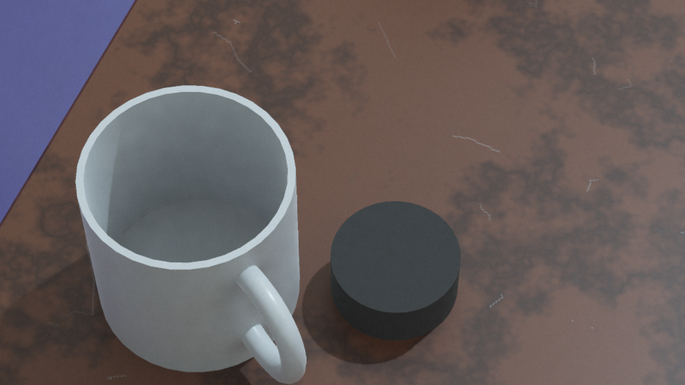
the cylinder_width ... 5.2cm
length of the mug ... 11.8cm
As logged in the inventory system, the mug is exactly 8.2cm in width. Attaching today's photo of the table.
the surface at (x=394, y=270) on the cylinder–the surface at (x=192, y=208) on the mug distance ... 9.8cm
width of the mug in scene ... 8.2cm
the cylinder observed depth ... 78.4cm
